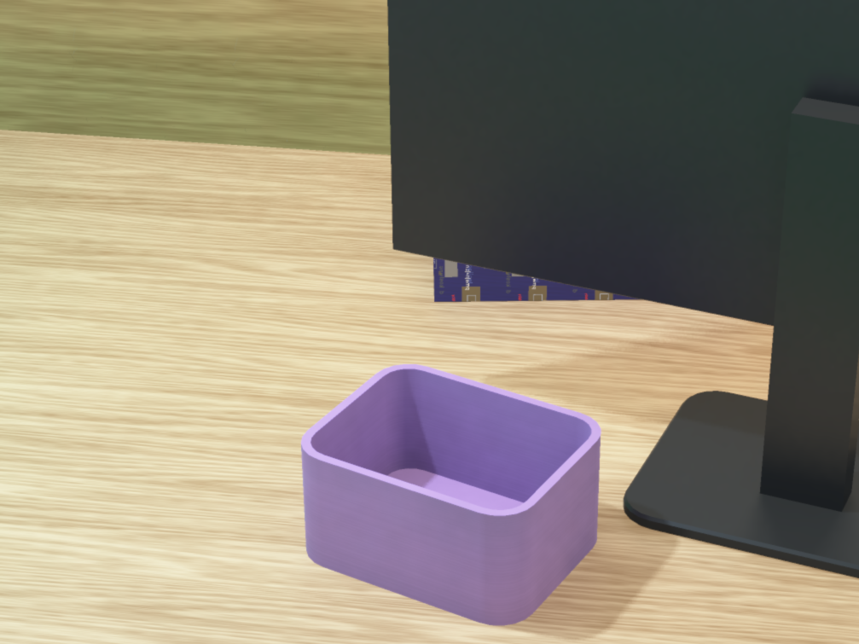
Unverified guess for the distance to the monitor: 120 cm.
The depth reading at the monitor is 135 cm.
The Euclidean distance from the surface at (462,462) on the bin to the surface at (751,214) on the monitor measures 25 cm.
